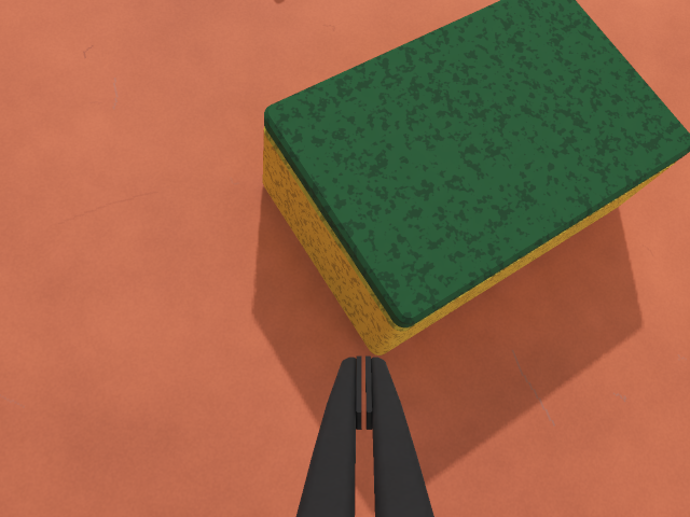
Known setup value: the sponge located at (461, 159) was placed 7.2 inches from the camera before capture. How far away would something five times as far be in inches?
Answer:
36
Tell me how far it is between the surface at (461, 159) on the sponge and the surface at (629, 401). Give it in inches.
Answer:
4.1
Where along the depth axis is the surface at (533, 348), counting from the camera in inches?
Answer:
8.5
